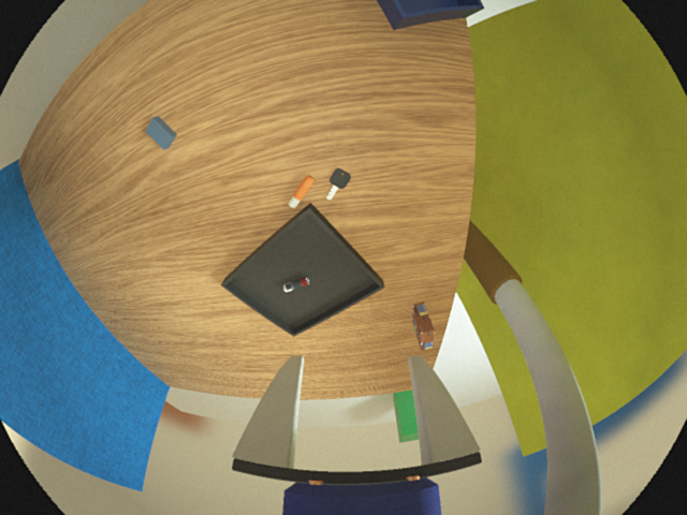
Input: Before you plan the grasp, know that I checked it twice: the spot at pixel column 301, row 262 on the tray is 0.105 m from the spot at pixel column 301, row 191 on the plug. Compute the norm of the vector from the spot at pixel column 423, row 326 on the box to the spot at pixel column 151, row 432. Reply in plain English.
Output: Measured in 3D, the distance from the spot at pixel column 423, row 326 on the box to the spot at pixel column 151, row 432 is 0.986 m.
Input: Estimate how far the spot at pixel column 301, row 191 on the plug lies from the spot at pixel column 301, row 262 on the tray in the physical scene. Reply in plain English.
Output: The distance from the spot at pixel column 301, row 262 on the tray to the spot at pixel column 301, row 191 on the plug is 0.105 m.
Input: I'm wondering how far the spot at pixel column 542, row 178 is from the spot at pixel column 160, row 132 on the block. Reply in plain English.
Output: The spot at pixel column 160, row 132 on the block and the spot at pixel column 542, row 178 are 0.635 m apart.
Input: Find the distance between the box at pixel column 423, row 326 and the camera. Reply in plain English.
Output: Measured from the camera, the box at pixel column 423, row 326 is 0.34 m away.
